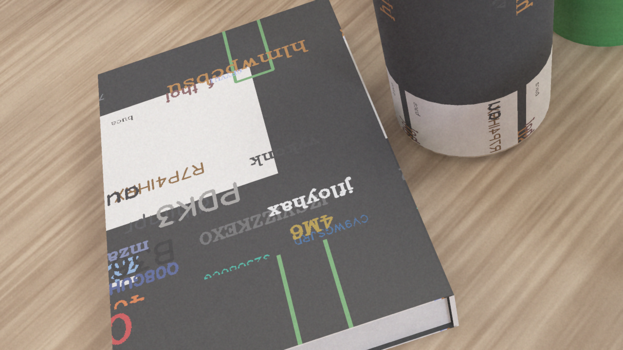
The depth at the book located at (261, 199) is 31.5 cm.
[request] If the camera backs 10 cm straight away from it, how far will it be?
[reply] 41.5 cm
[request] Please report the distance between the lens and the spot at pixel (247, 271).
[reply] Roughly 29.3 cm
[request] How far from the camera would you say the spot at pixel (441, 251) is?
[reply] Roughly 30.9 cm
